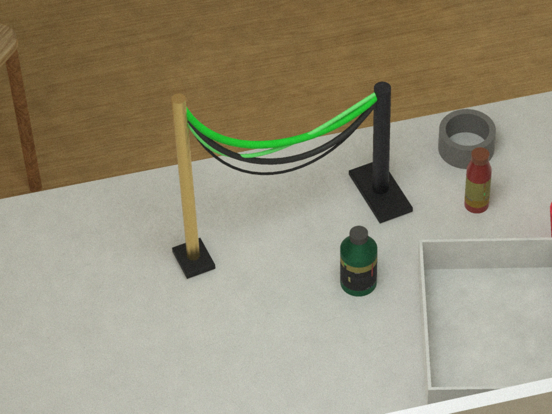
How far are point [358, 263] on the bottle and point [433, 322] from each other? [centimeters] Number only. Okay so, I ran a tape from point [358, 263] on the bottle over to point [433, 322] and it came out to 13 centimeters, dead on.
13

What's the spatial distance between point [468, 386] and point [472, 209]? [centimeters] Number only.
30

